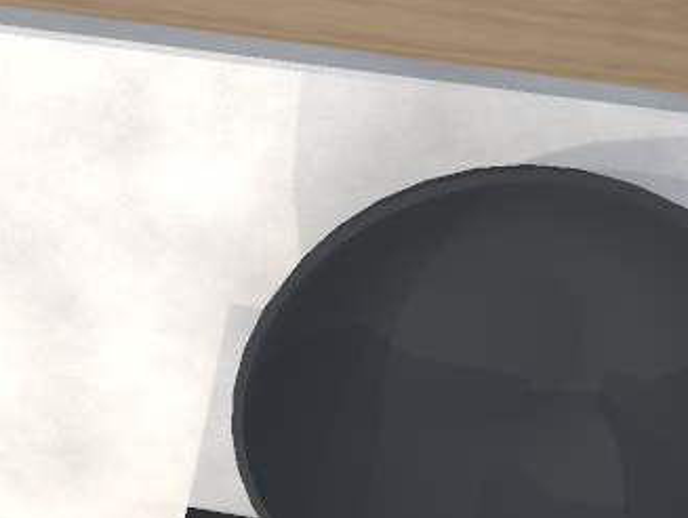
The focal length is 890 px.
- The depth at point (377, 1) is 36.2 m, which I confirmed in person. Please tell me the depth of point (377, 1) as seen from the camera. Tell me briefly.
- That 36.2 m doesn't fit this picture. I'd estimate 36.2 in.
